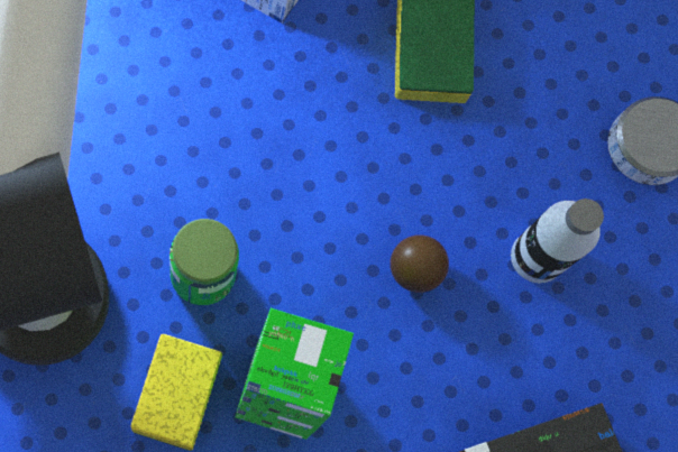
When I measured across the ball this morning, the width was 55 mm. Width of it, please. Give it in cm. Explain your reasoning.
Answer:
Real size ≈ 5.5 cm (as stated)
So the width is 5.5 cm.
